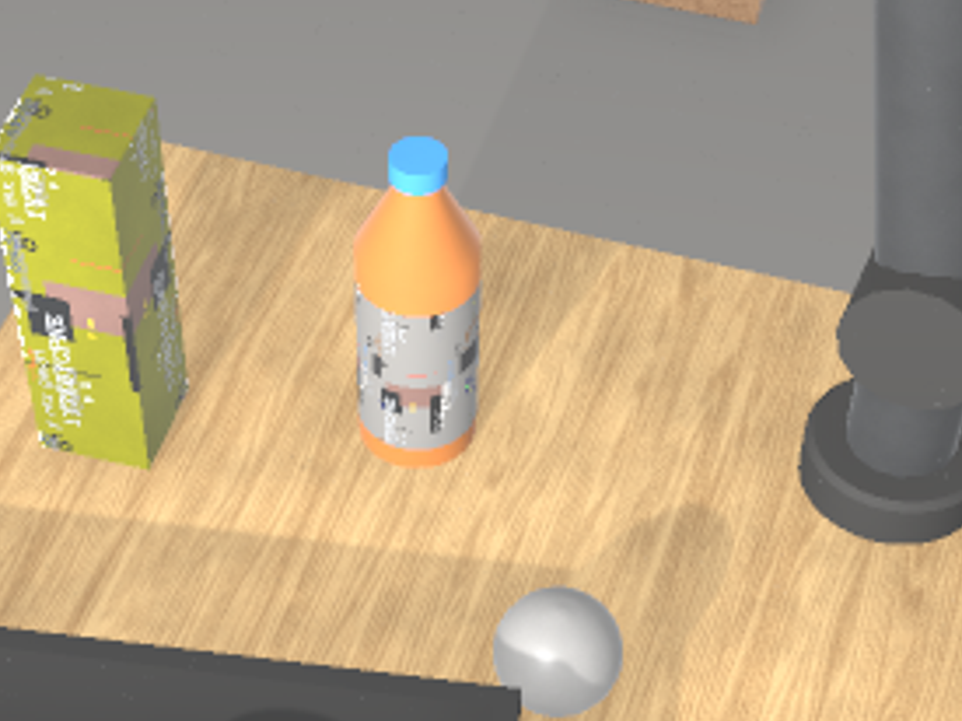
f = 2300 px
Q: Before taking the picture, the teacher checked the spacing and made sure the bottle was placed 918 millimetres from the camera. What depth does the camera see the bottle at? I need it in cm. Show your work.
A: Depth = 91.8 cm, as given
So the depth is 91.8 cm.
